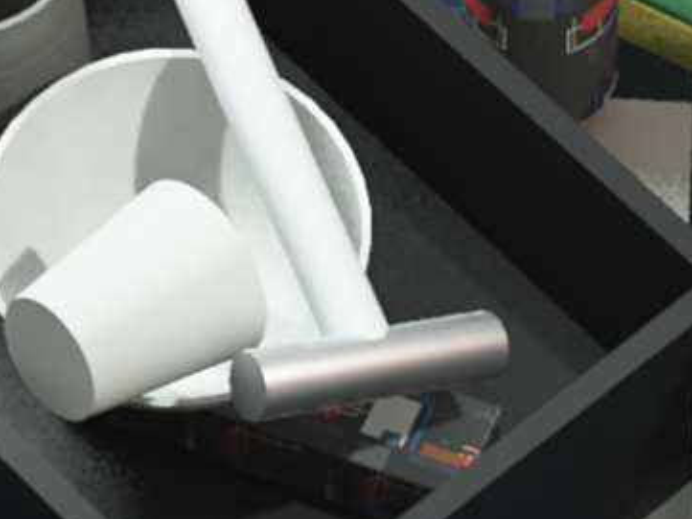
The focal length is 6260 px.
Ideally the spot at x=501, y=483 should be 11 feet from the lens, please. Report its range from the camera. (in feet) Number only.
7.6

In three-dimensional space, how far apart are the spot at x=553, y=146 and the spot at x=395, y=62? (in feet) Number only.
0.3

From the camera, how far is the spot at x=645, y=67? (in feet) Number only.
8.4

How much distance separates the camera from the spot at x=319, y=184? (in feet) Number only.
7.9

